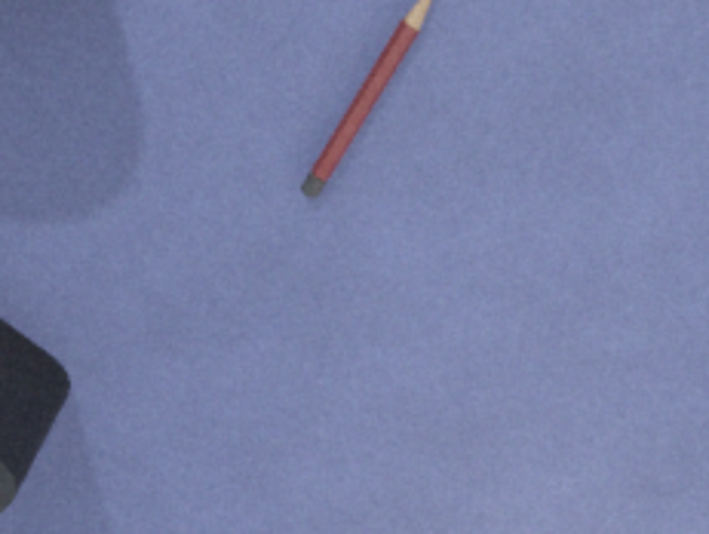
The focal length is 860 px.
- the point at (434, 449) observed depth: 42.1 cm
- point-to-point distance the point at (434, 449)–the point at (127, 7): 23.6 cm
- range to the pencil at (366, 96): 33.5 cm
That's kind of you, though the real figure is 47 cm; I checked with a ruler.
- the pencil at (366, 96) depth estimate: 47 cm
